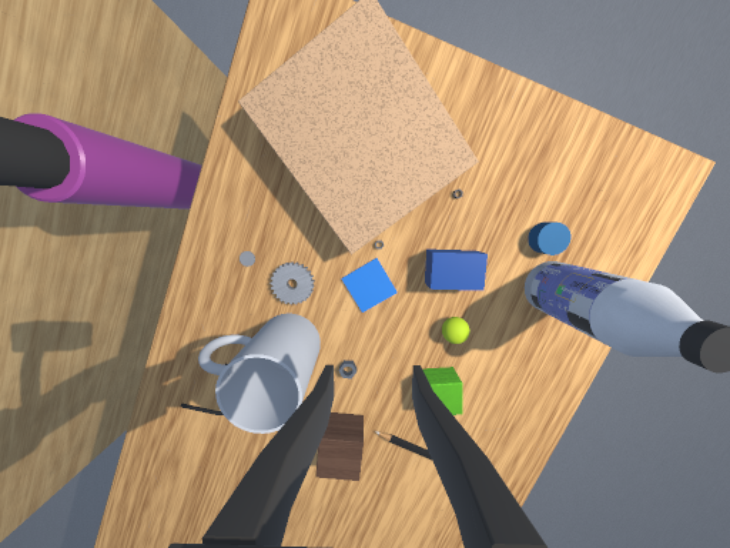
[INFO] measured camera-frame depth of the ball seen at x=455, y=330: 13.8in
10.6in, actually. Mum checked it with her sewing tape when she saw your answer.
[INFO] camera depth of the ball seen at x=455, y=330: 10.6in
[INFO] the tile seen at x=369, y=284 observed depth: 11.1in
